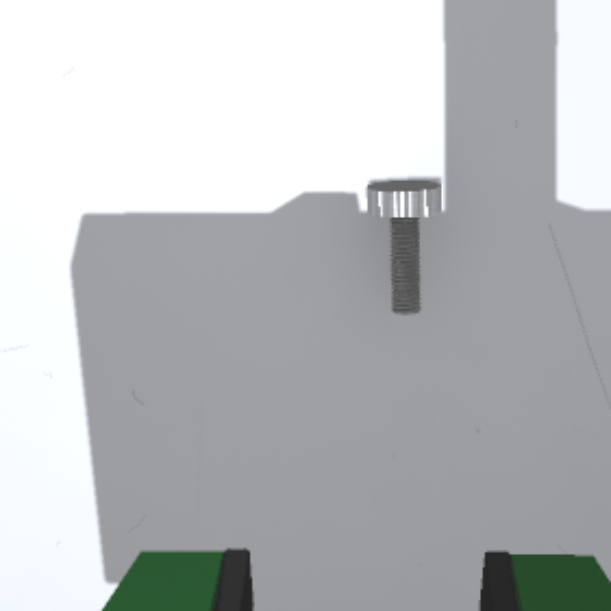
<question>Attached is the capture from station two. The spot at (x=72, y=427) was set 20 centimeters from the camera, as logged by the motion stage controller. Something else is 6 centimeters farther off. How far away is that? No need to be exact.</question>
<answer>26 centimeters</answer>
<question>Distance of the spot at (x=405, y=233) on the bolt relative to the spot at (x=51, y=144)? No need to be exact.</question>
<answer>7 centimeters</answer>
